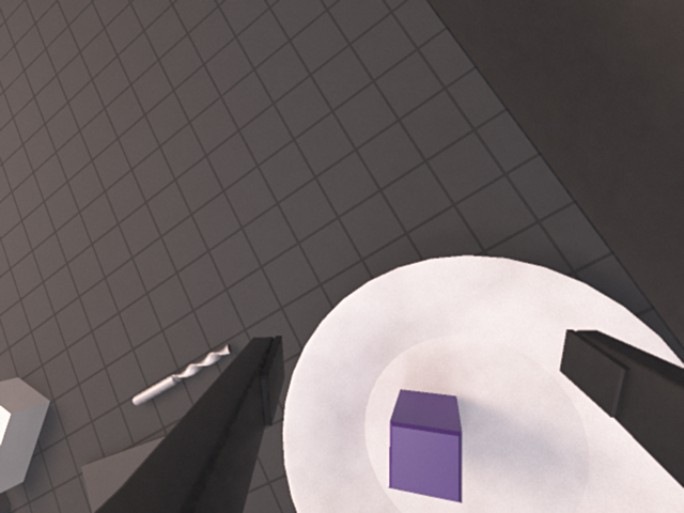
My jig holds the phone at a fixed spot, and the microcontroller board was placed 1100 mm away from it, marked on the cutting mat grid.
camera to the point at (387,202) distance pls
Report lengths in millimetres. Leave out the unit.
199
